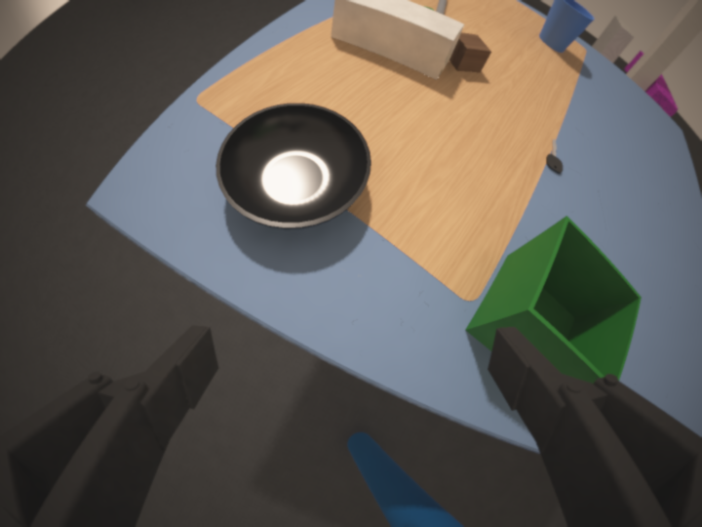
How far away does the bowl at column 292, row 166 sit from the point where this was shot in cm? About 25 centimeters.
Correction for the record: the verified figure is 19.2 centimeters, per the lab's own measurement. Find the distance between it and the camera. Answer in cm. 19.2 centimeters.
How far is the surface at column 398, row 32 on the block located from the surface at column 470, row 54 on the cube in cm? About 7 centimeters.
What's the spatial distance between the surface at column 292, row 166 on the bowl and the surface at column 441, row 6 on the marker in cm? About 29.3 centimeters.
